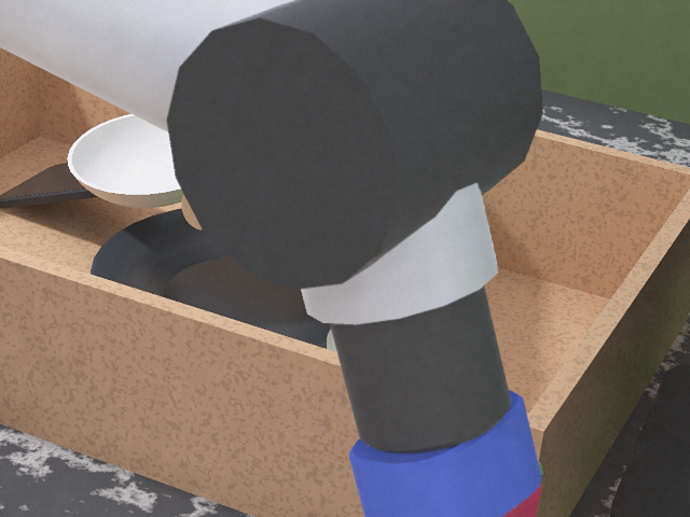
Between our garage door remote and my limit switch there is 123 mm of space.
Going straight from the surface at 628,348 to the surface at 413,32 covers 485 mm.
